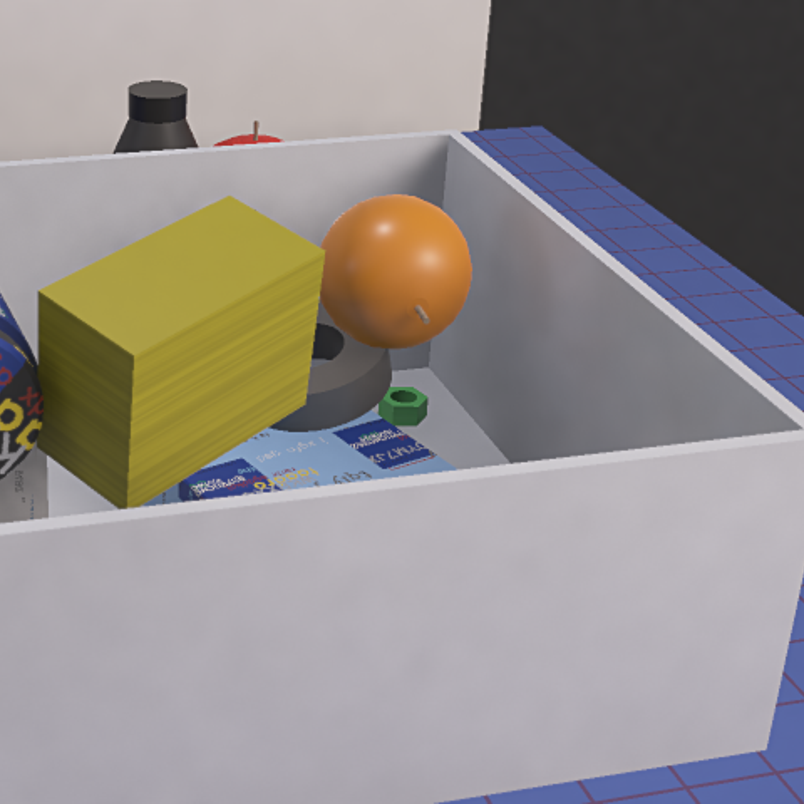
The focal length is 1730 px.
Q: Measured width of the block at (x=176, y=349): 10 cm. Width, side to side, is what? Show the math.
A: Physical size = 10.0 cm (from the question)
No estimate is needed, so the answer is 10.0 cm.
